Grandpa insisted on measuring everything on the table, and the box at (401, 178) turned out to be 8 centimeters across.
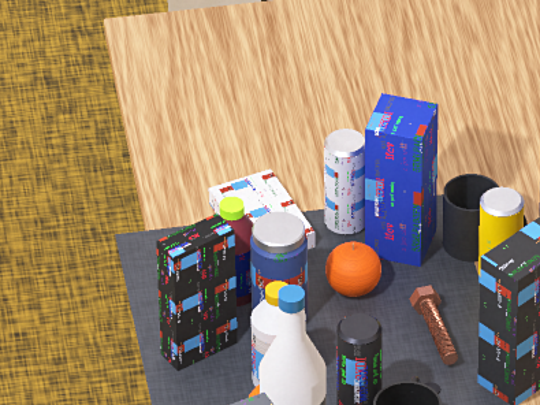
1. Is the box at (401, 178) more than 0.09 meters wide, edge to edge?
no
